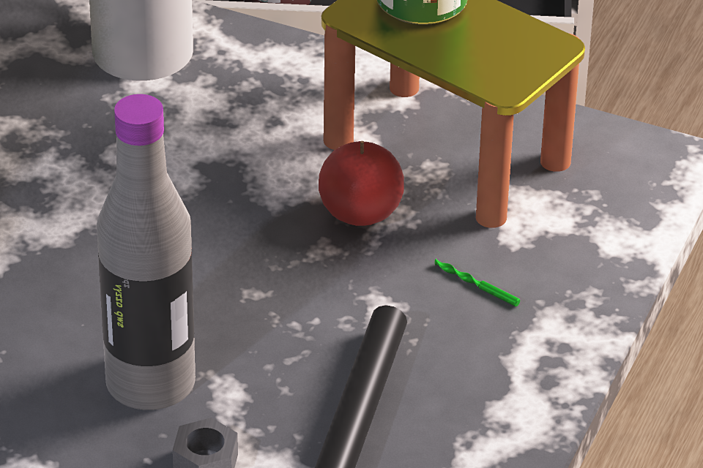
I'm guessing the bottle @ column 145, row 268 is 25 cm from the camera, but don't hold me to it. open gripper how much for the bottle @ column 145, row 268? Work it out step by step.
Depth: about 181.6 cm
Edge pixels: (98, 253), (191, 250)
Span in the image = sqrt((191 - 98)^2 + (253 - 250)^2) = 93 px
Focal length: about 2850 px
Real span = depth * span in the image / focal length = 181.6 * 93 / 2850 = 5.9 cm
